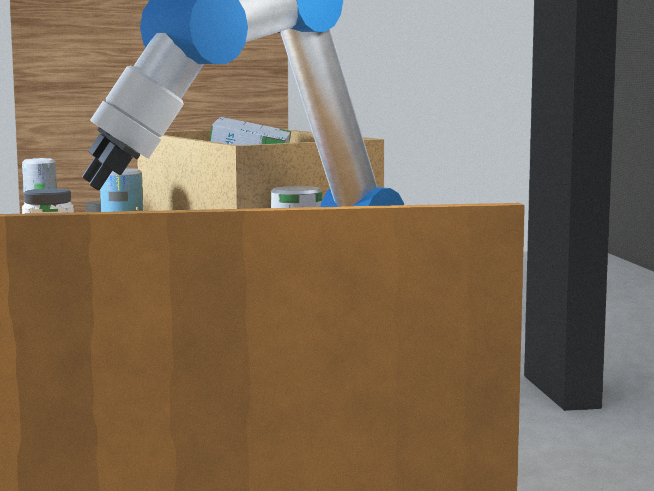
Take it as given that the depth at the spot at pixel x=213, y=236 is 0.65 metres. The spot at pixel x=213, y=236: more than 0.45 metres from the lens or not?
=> Yes
